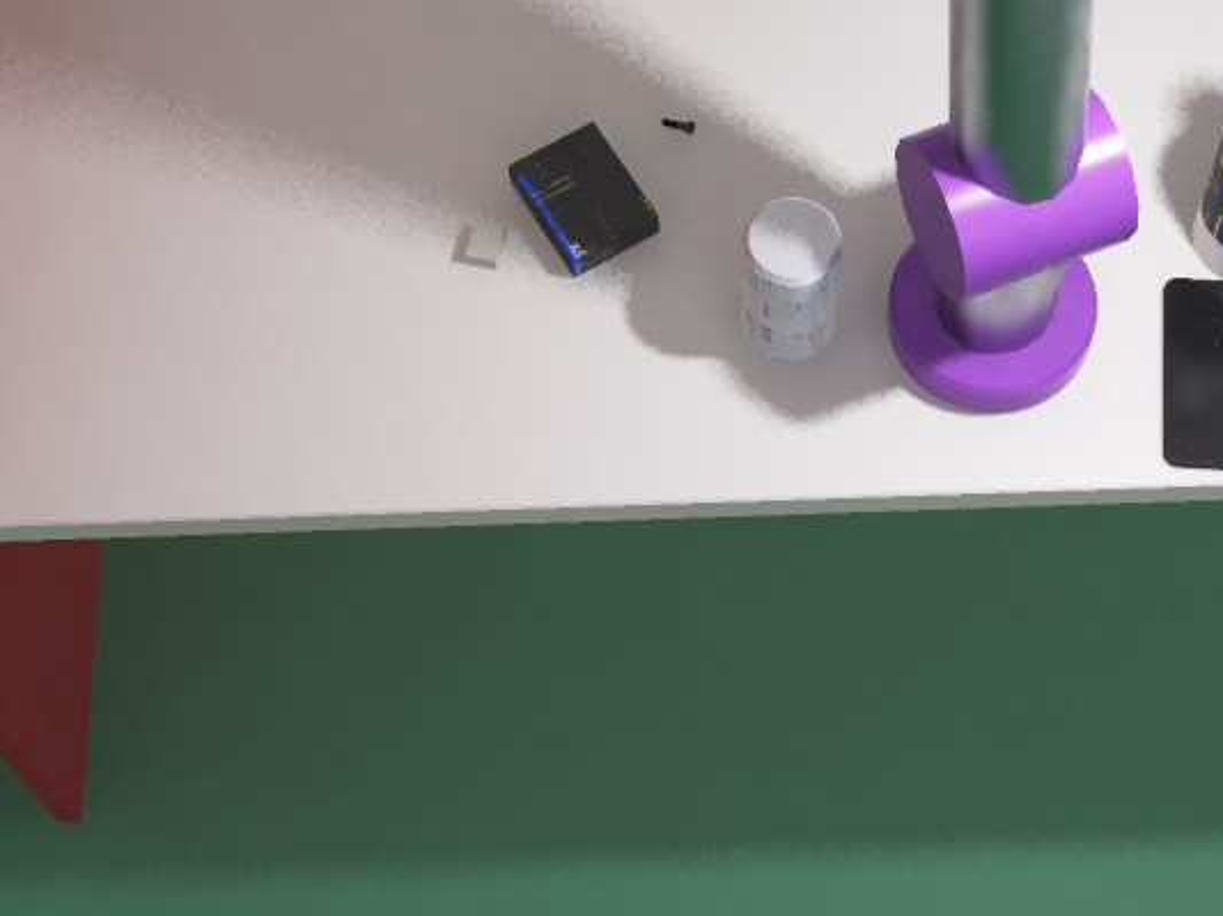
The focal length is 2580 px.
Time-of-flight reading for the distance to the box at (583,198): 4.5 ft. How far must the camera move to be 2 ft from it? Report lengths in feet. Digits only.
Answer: 2.5
